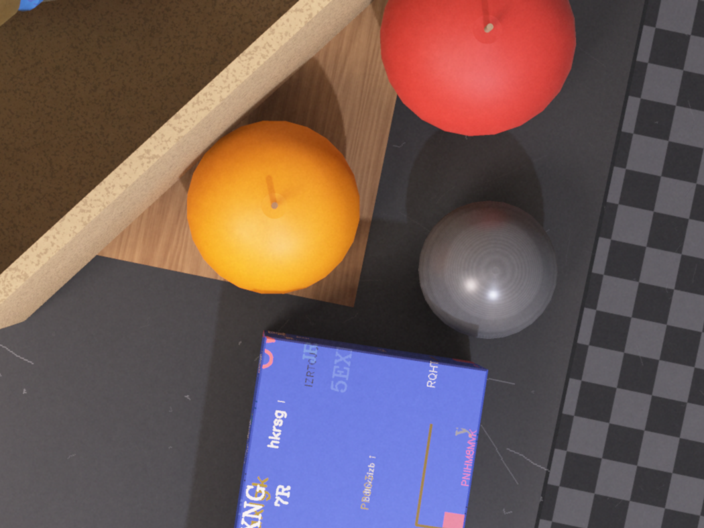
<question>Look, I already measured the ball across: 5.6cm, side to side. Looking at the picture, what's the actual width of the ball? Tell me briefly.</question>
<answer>I'll go with the given 5.6cm.</answer>
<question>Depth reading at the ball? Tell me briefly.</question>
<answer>The depth is 89.5cm.</answer>
